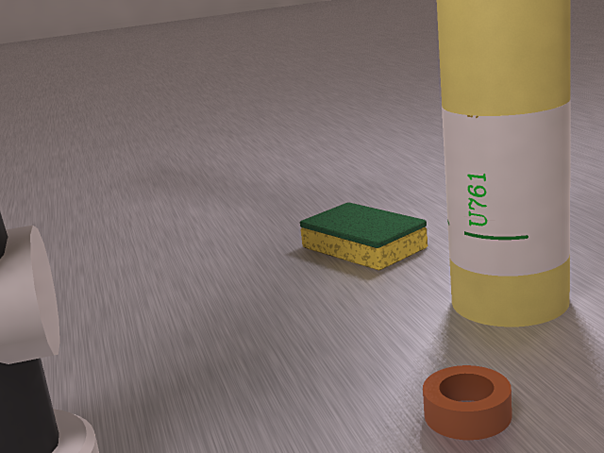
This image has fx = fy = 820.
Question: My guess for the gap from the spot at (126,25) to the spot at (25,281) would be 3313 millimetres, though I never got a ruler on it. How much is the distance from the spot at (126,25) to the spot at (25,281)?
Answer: About 3208 millimetres

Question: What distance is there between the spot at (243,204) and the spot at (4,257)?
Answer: About 547 millimetres

